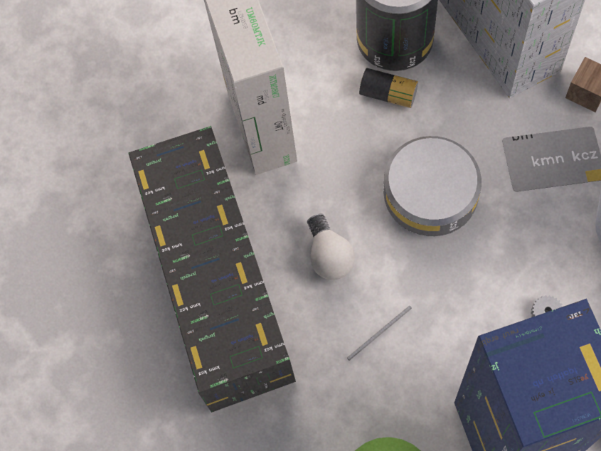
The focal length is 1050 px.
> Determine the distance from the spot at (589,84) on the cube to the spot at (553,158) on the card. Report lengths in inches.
Approx. 3 in.
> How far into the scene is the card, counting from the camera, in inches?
Approx. 37.5 in.
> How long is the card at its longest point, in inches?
Approx. 3.3 in.
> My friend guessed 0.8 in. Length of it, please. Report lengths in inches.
Approx. 3.3 in.
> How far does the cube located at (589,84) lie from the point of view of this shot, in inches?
Approx. 37.5 in.
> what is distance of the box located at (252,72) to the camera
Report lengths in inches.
Approx. 31.3 in.
